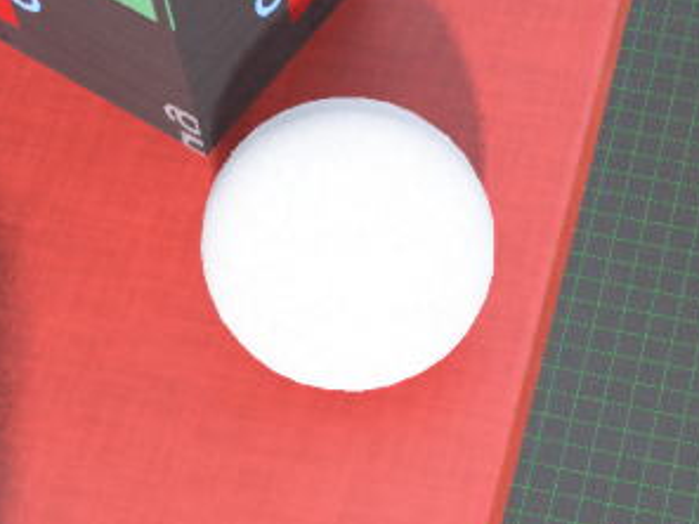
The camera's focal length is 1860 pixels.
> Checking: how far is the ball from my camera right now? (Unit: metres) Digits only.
0.335
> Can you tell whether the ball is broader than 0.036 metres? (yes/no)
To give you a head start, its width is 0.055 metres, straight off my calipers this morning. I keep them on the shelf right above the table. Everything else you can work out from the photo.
Yes.
